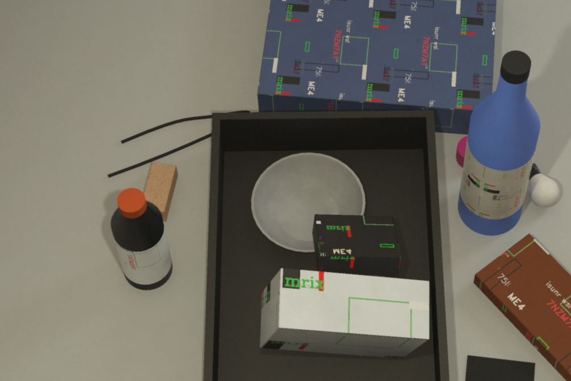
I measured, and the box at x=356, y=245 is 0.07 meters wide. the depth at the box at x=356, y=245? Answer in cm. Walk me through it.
Physical size = 7.0 cm (as stated)
Opposite edges: (314, 244), (398, 246)
Size in pixels = sqrt((398 - 314)^2 + (246 - 244)^2) = 84 px
Focal length ≈ 1450 px
Depth = focal length * physical size / size in pixels = 1450 * 7.0 / 84 = 120.8 cm
